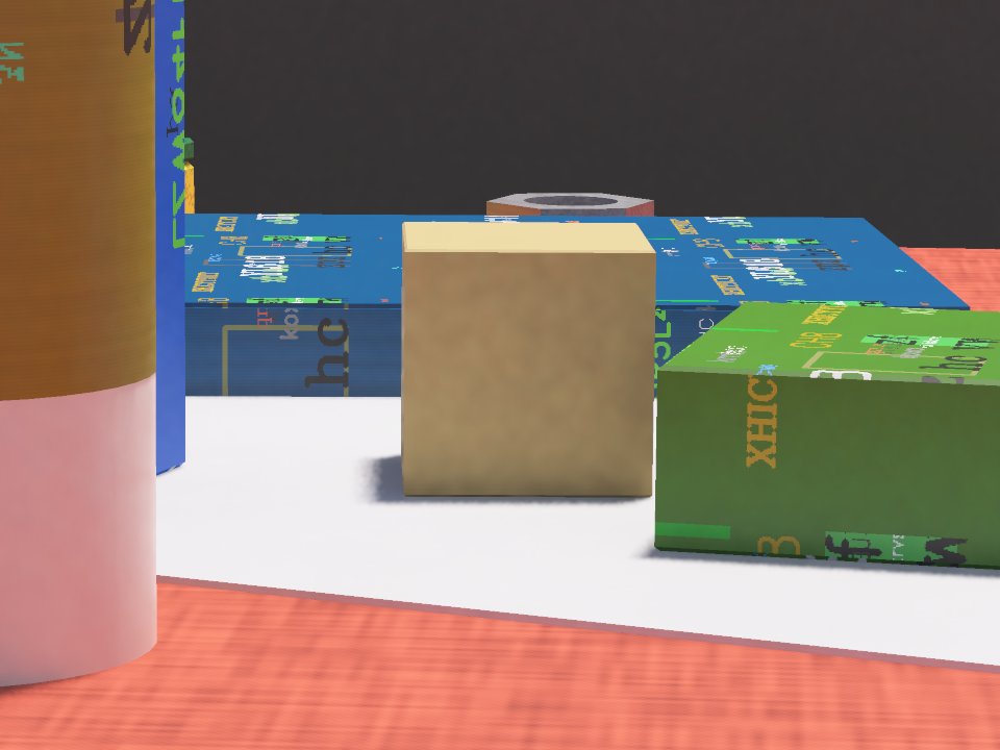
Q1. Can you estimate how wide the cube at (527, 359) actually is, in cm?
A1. Approx. 4.4 cm.

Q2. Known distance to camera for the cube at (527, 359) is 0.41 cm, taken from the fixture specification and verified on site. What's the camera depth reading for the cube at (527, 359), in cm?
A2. Roughly 63.9 cm. The 0.41 cm figure must have the wrong number or unit.

